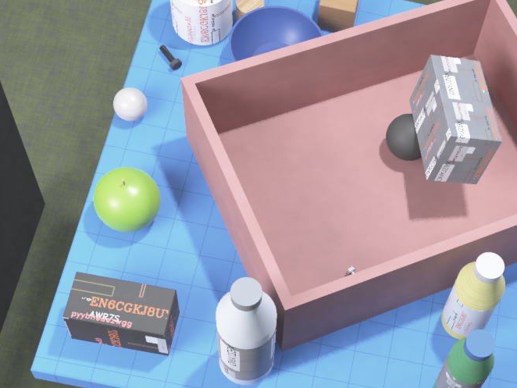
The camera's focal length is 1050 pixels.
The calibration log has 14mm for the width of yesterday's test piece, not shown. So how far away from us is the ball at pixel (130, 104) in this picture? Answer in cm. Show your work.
Real size ≈ 3.9 cm
Edge pixels: (113, 104), (147, 104)
Size in pixels = 147 − 113 = 34 px
Distance from the camera = focal length × real size ÷ size in pixels = 1050 × 3.9 ÷ 34 = 120.4 cm
